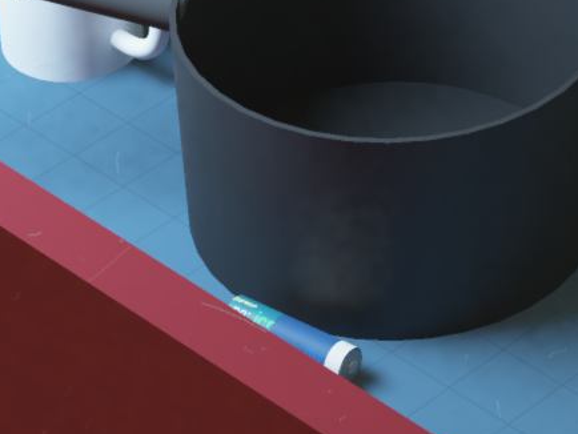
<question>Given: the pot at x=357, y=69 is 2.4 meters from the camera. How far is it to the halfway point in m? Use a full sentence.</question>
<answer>That would be 1.2 meters.</answer>
